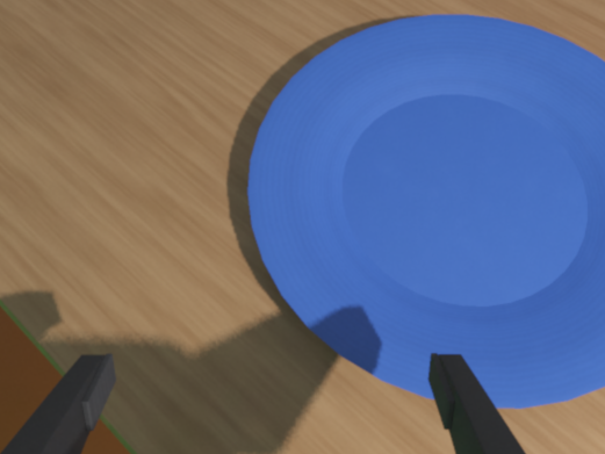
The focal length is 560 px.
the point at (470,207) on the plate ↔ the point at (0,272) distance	0.205 meters
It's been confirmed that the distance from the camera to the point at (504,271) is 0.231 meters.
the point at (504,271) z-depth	0.231 meters
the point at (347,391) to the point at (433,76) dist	0.154 meters
